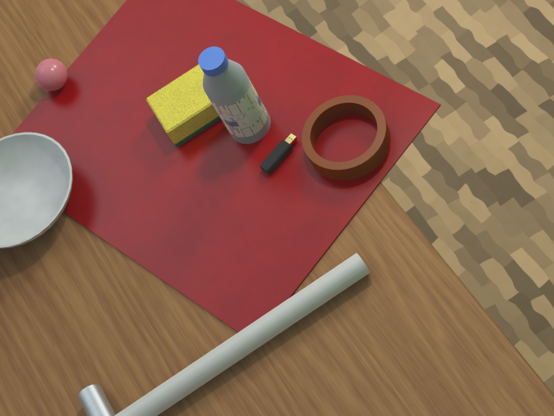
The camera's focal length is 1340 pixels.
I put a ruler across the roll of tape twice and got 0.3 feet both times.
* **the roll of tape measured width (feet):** 0.3
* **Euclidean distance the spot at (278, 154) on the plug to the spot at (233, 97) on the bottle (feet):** 0.3
